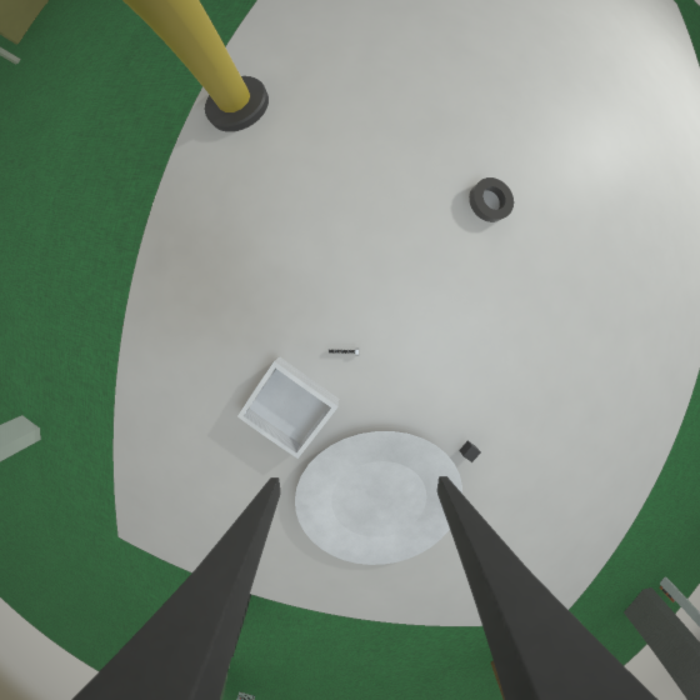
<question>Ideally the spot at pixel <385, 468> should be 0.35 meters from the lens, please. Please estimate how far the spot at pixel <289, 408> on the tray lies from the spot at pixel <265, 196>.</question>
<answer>0.275 meters</answer>
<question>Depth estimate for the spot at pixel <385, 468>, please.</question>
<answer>0.434 meters</answer>
